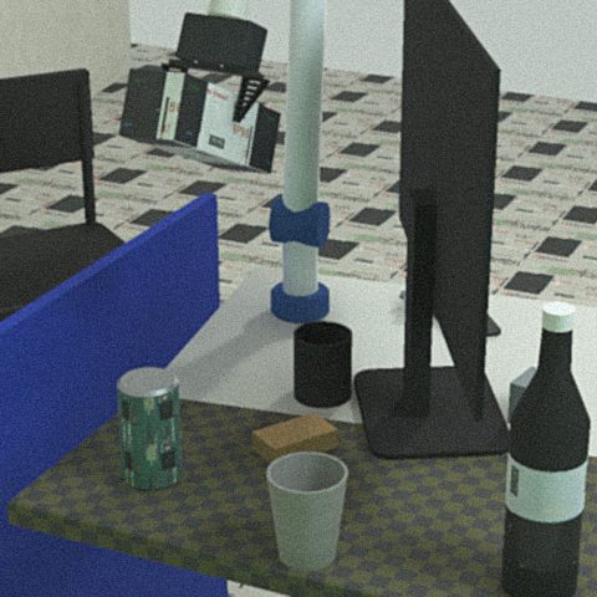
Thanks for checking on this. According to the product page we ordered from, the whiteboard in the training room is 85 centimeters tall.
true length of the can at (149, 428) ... 13 centimeters
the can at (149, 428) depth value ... 159 centimeters
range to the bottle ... 138 centimeters
